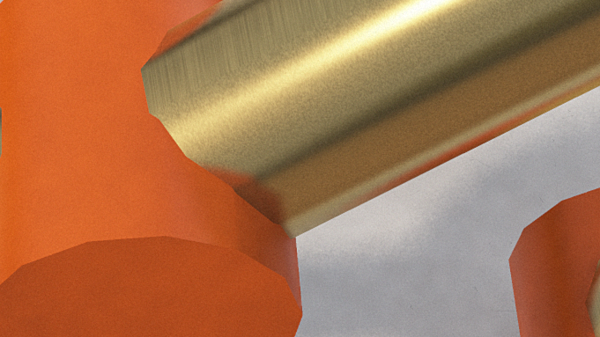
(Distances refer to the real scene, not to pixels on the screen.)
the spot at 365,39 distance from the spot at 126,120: 8.5 centimeters
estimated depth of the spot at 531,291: 96.4 centimeters
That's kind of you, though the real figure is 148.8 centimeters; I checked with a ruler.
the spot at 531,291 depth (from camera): 148.8 centimeters
